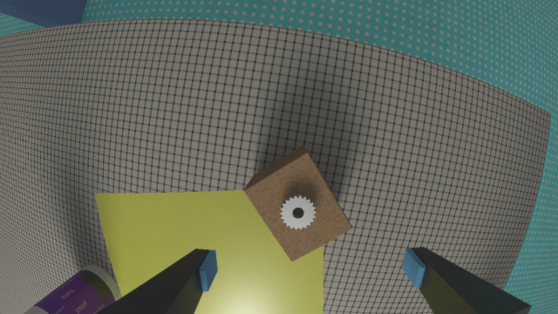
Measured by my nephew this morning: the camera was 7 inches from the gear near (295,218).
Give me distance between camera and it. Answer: 7 inches
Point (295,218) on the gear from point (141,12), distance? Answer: 56.1 inches
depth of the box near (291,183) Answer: 7.2 inches
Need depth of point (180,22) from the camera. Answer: 9.1 inches
